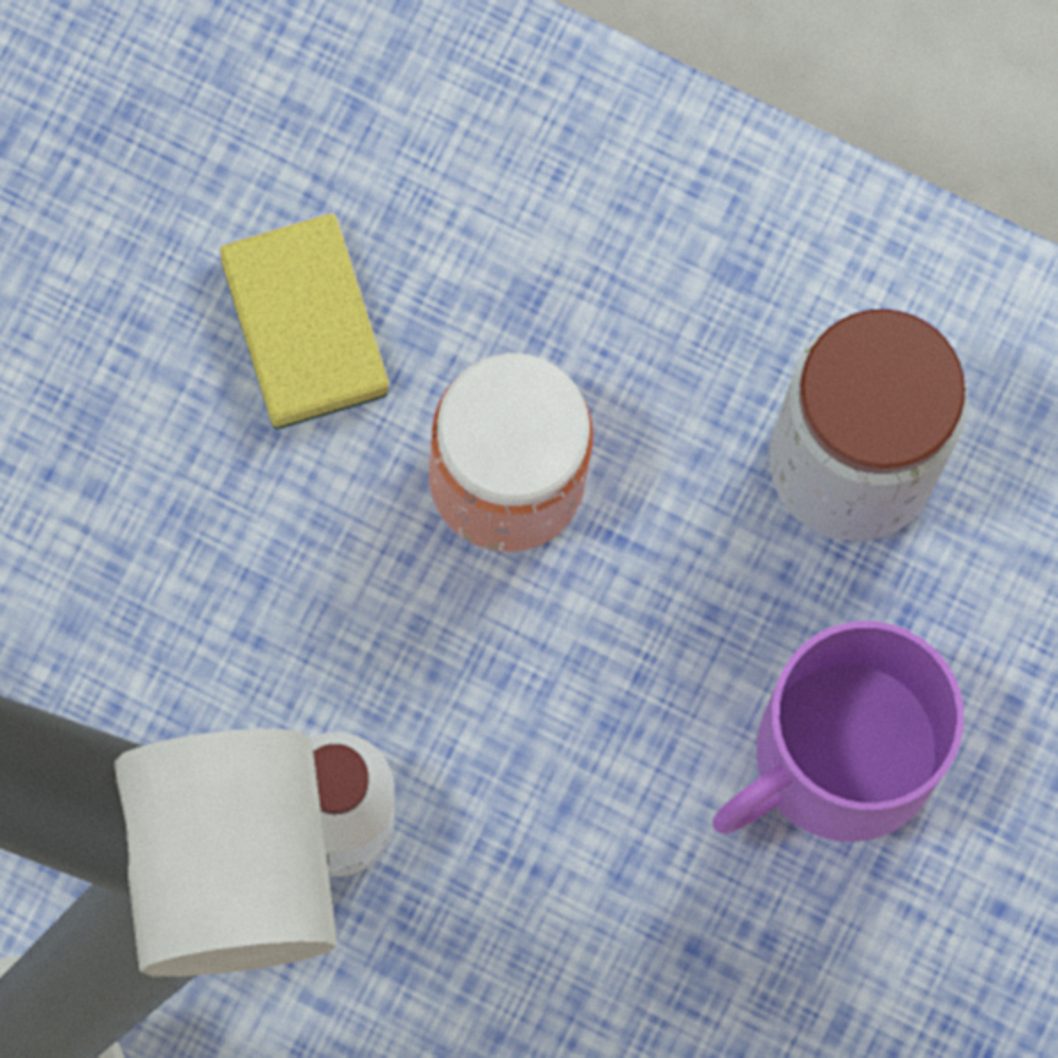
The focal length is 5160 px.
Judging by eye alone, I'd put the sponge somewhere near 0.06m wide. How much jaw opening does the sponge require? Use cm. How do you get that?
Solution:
Depth ≈ 240.0 cm
Opposite edges: (246, 339), (362, 303)
Apparent size = √((362 - 246)² + (339 - 303)²) = 121 px
True size = depth × apparent size / focal length = 240.0 × 121 / 5160 = 5.6 cm
